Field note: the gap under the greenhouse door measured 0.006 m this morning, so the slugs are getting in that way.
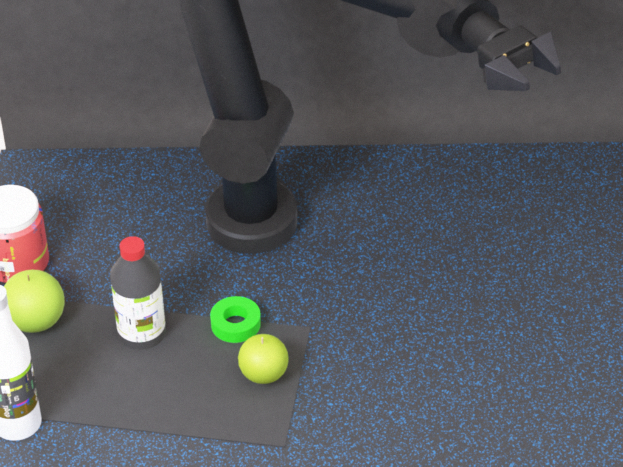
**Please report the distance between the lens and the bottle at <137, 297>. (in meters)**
2.48 m

